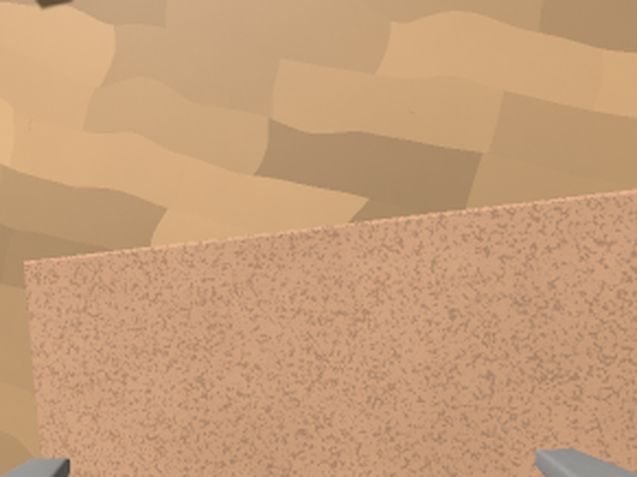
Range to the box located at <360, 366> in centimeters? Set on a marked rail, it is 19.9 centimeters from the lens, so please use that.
19.9 centimeters
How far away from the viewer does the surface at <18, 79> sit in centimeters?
~28.1 centimeters
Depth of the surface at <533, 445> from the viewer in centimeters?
~19 centimeters
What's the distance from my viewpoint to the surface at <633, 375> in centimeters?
~18.6 centimeters
